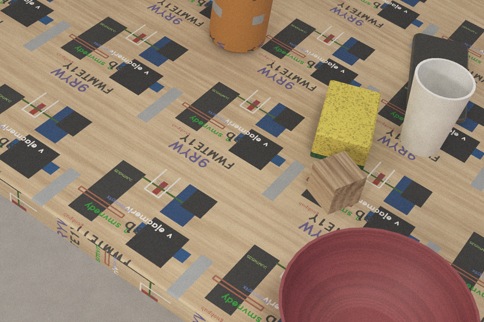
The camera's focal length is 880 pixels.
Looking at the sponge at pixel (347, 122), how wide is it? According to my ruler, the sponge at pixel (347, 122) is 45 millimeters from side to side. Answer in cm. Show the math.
True size: about 4.5 cm (from the question)
There's nothing to calculate: the width is 4.5 cm.
